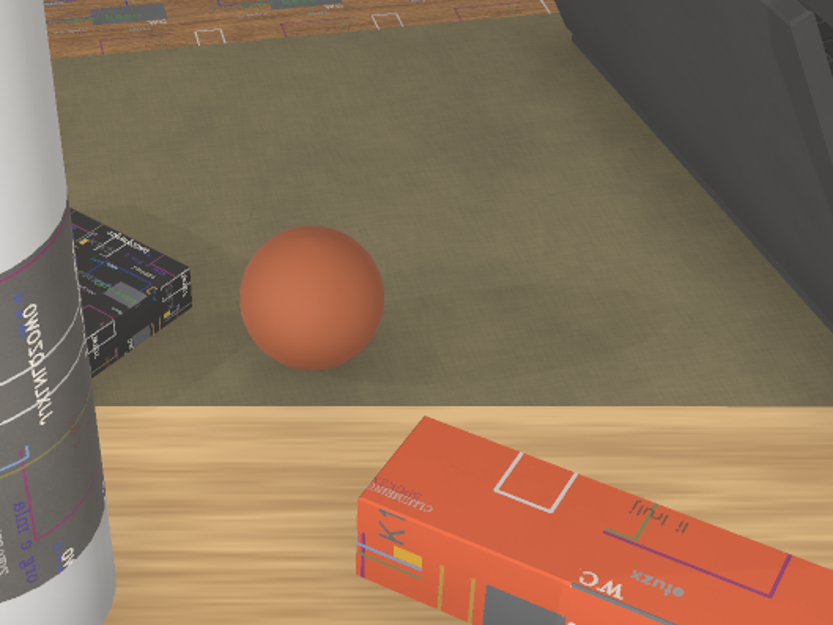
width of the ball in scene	5.4 cm
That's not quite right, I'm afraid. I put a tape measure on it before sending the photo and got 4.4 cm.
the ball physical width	4.4 cm
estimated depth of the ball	46.8 cm
